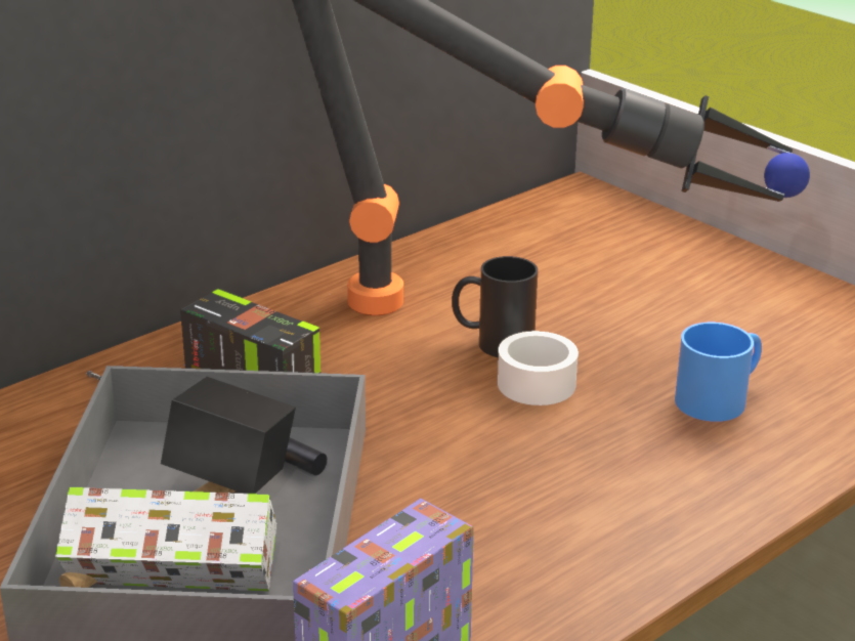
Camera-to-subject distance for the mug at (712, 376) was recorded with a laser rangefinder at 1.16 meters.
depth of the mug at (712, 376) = 1.16 meters.
